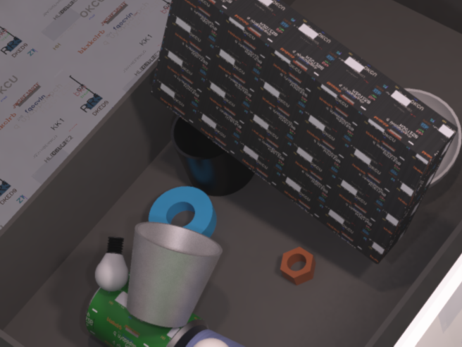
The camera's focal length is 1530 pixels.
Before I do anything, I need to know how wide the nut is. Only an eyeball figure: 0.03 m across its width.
Roughly 0.04 m.
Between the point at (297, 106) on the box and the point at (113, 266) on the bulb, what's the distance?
Roughly 0.26 m.
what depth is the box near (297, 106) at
Roughly 1.45 m.
